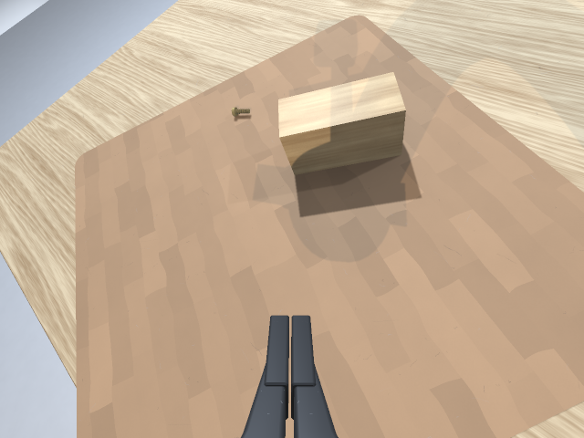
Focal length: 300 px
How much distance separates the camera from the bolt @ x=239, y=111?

33.5 centimetres.

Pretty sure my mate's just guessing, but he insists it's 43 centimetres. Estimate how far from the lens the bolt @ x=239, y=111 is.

33.5 centimetres.

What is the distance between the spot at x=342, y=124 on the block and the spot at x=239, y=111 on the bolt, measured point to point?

15 centimetres.

